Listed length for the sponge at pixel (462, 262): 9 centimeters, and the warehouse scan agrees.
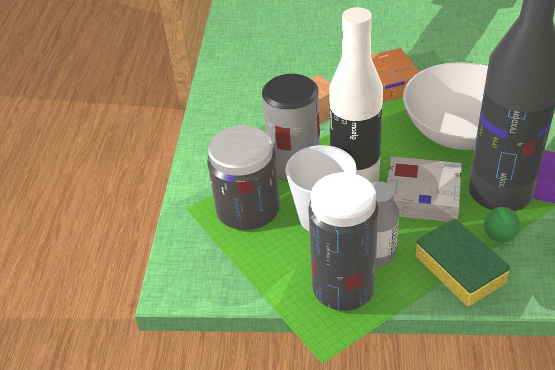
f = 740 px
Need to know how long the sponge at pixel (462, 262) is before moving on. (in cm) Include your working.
True size ≈ 9.0 cm (from the question)
Answer: 9.0 cm
